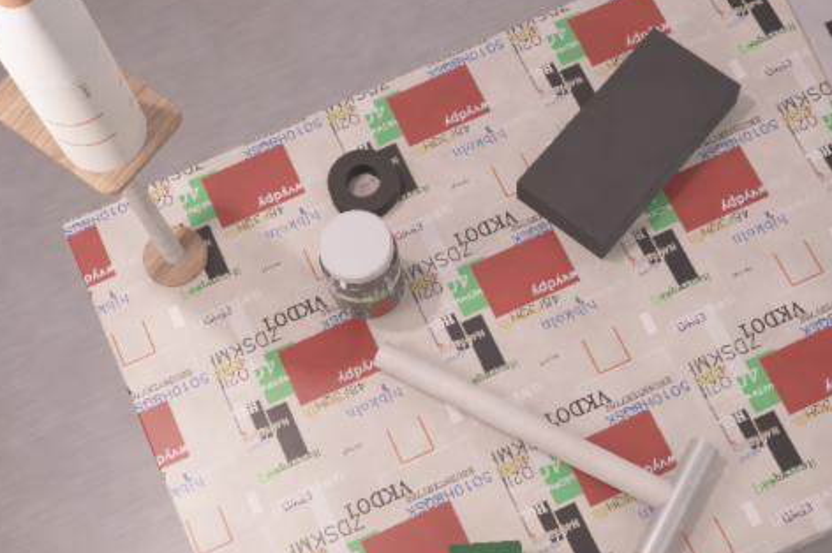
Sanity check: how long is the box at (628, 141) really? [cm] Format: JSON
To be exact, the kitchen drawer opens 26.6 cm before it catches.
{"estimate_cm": 20.7}
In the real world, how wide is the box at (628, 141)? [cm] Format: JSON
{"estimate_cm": 10.3}
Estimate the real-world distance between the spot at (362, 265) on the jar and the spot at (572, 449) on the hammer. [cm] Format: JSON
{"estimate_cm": 23.3}
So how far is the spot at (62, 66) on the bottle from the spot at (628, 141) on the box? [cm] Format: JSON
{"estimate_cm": 55.3}
